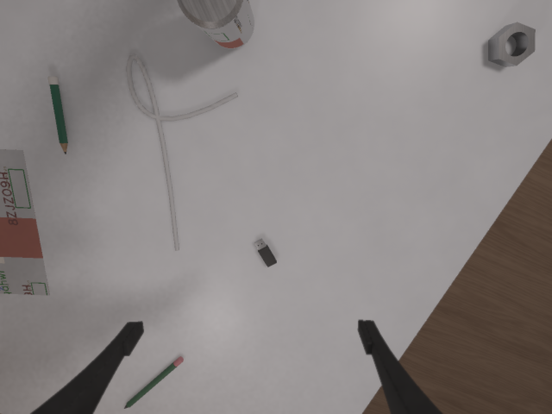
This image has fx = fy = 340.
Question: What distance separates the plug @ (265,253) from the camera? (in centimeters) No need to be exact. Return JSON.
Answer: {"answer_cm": 46}

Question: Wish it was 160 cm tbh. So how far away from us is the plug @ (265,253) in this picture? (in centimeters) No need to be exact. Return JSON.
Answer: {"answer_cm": 46}

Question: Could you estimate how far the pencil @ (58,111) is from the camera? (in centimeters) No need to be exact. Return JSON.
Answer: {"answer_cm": 41}

